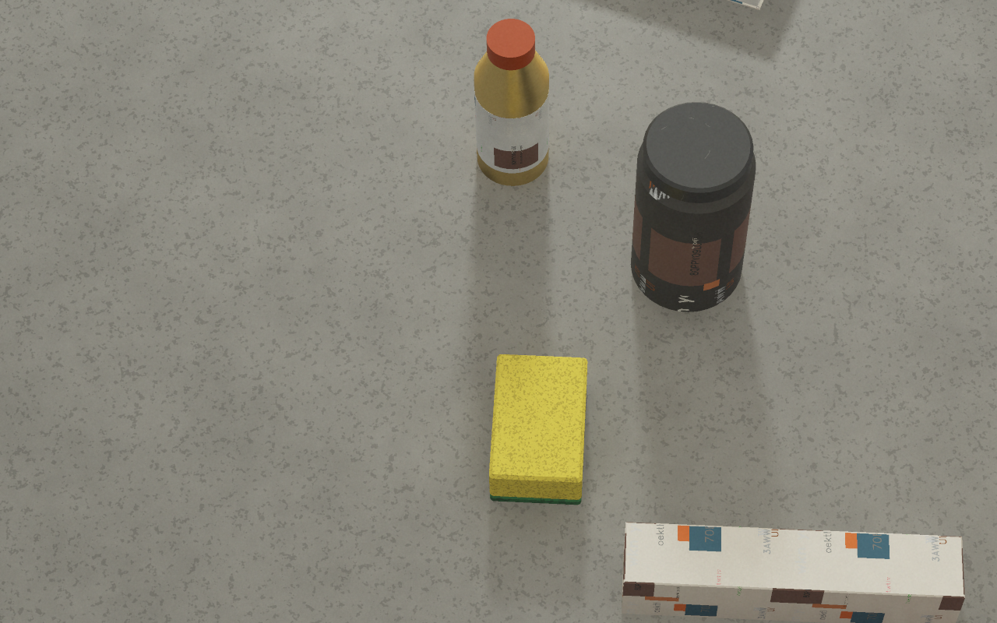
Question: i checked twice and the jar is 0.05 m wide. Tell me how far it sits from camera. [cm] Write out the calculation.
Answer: Real size ~ 5.0 cm (from the question)
Endpoints: (634, 202), (749, 211)
Size in pixels = sqrt((749 - 634)**2 + (211 - 202)**2) = 115 px
Focal length ~ 2370 px
Distance = focal length * real size / size in pixels = 2370 * 5.0 / 115 = 103.0 cm
